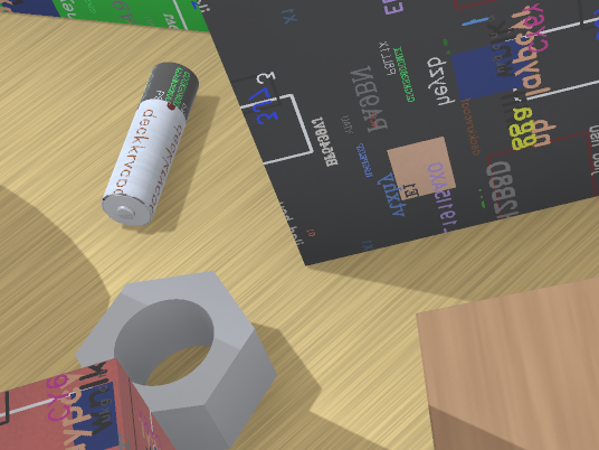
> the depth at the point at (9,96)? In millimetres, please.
Roughly 422 mm.
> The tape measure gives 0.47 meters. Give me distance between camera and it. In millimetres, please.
It's 470 mm.
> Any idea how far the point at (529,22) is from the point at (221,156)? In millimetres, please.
I get 131 mm.
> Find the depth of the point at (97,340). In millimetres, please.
That's 361 mm.
